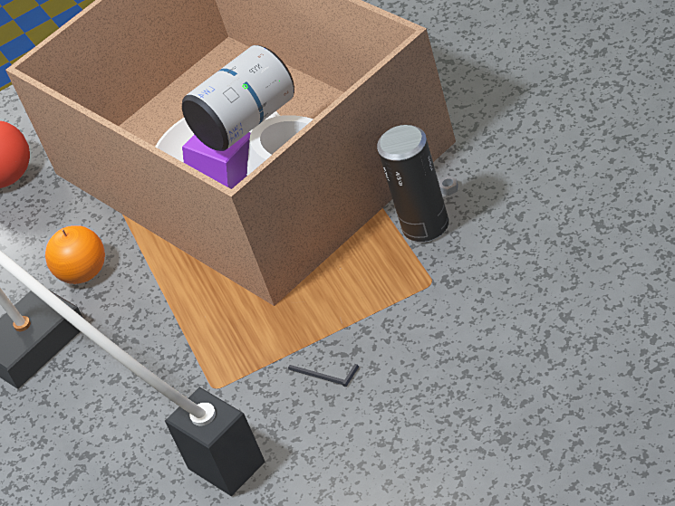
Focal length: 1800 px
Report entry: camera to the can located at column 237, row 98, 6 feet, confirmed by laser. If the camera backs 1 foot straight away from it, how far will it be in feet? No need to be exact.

7 feet

